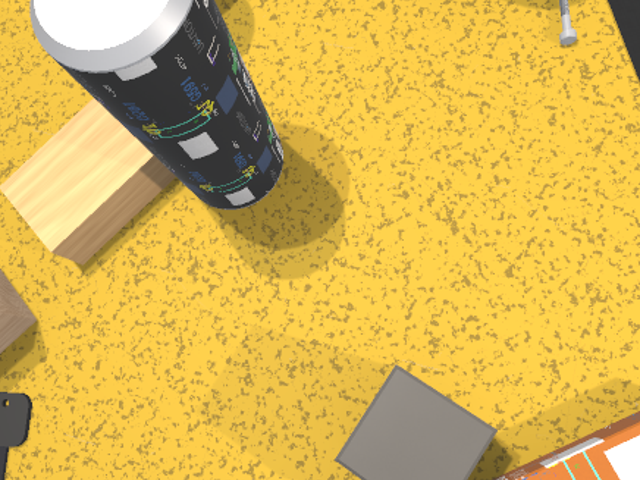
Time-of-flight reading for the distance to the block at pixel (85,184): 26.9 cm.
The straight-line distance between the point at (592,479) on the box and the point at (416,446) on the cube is 7.3 cm.
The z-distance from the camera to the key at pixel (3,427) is 26.7 cm.
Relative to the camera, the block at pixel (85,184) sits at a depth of 26.9 cm.
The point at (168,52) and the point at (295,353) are 15 cm apart.
